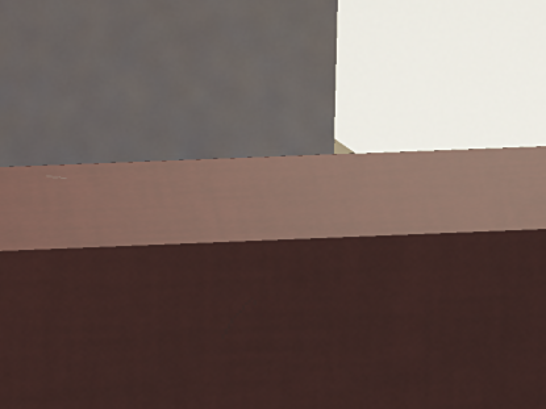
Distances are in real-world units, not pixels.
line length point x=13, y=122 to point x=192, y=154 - 0.041 metres
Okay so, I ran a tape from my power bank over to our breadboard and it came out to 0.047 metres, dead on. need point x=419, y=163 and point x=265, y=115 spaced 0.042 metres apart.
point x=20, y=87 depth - 1.133 metres
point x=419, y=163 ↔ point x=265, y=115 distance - 0.564 metres
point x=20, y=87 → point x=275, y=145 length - 0.059 metres
